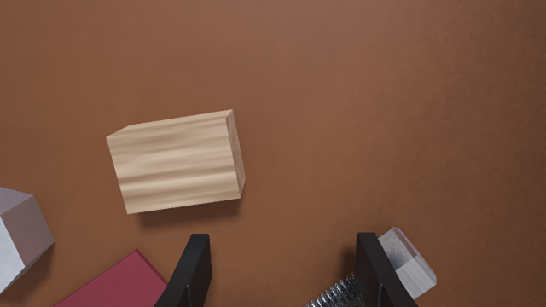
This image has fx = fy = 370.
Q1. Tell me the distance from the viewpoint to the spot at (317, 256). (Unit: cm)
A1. 16.4

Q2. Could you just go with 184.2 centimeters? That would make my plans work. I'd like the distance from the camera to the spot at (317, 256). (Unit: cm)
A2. 16.4

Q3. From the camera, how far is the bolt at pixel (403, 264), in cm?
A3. 13.7

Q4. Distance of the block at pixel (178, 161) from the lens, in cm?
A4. 13.1

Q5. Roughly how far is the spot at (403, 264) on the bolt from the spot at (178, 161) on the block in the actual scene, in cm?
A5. 8.9

